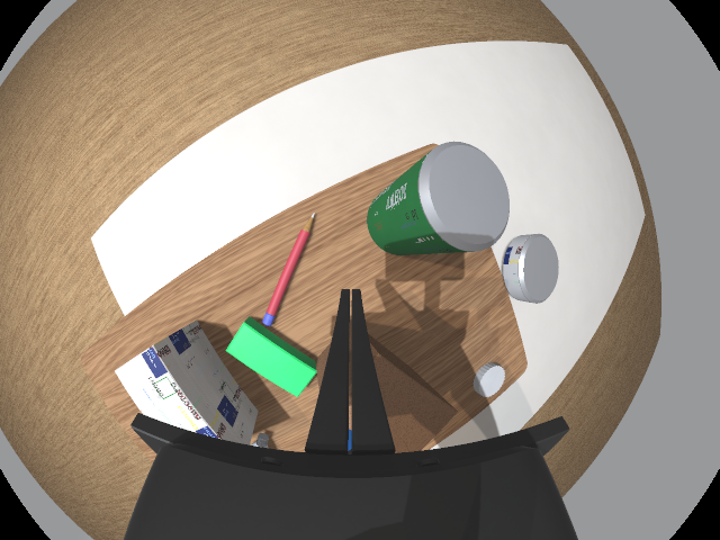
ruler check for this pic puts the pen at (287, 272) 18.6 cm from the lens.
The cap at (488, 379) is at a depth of 22.8 cm.
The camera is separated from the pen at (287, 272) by 18.6 cm.
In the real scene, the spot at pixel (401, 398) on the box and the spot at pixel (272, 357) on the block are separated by 9.7 cm, point to point.
